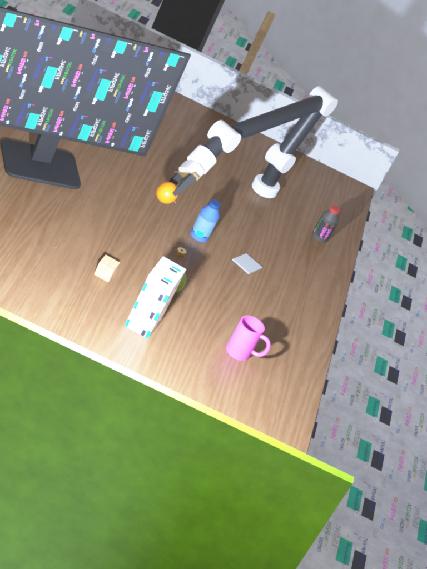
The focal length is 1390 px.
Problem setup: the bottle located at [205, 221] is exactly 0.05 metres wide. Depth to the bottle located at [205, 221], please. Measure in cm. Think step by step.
Physical size = 5.0 cm, as given
Endpoints: (198, 216), (215, 224)
Apparent size = √((215 − 198)² + (224 − 216)²) = 19 px
Depth = focal length × physical size ÷ apparent size = 1390 × 5.0 ÷ 19 = 365.8 cm
